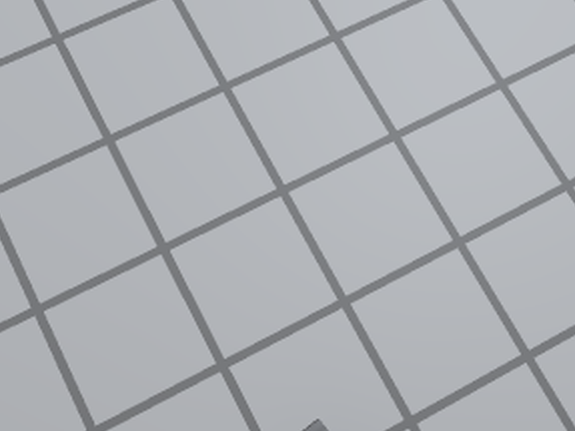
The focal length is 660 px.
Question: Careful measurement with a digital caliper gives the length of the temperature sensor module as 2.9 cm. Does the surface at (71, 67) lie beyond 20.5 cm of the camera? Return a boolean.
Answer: False

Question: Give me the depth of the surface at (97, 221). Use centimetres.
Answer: Roughly 12.1 cm

